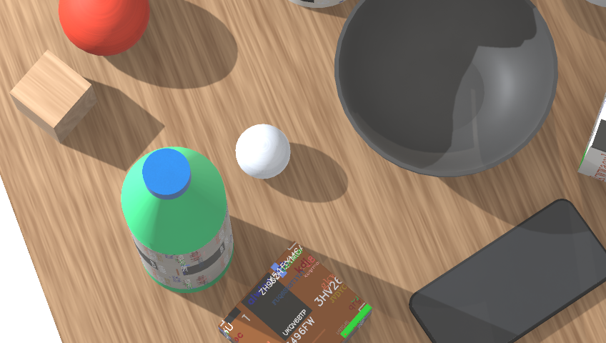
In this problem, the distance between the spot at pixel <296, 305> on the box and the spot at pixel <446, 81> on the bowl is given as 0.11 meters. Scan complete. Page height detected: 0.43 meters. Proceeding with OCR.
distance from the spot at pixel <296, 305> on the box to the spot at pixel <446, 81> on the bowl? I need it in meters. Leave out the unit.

0.11

